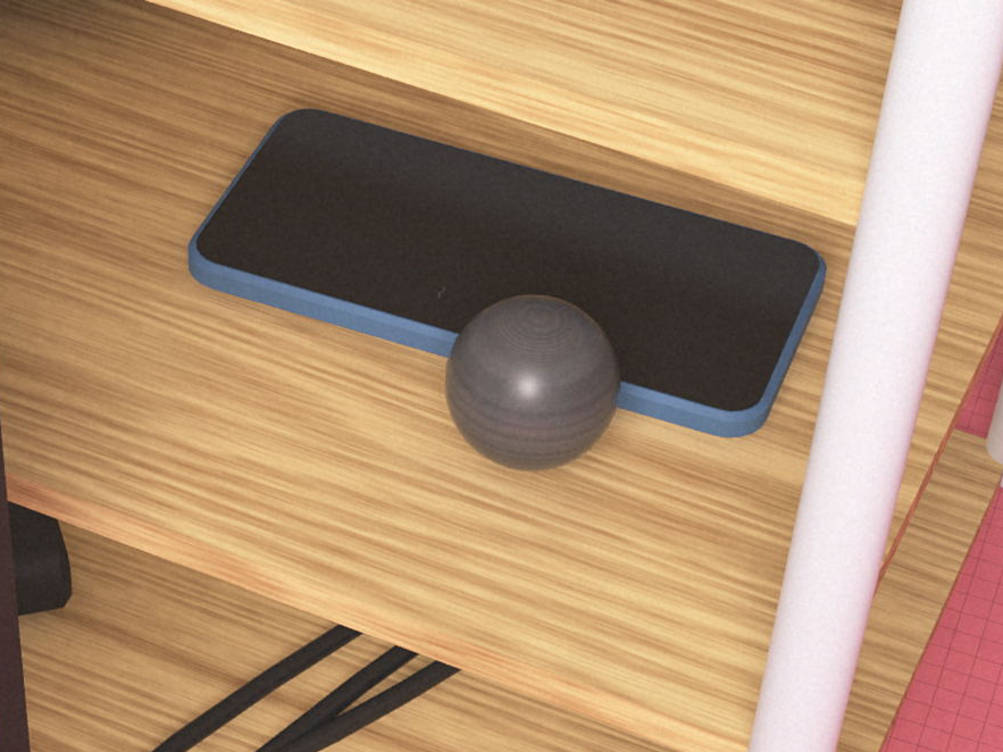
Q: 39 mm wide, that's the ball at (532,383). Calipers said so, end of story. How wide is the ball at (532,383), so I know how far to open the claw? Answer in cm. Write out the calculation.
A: Actual size ≈ 3.9 cm (your figure)
Answer: 3.9 cm
